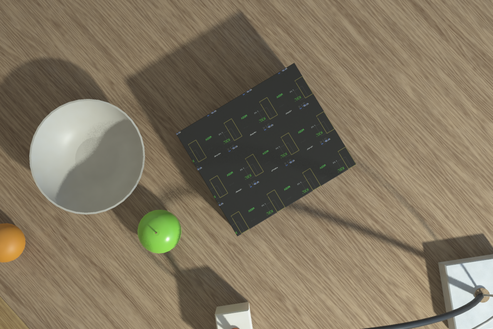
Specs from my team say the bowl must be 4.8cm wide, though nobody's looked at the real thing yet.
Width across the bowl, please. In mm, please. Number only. 193
